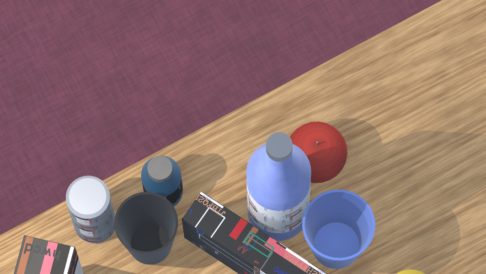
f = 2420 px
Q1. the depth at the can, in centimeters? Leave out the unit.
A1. 289

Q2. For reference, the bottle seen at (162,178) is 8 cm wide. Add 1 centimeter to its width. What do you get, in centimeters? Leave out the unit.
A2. 9

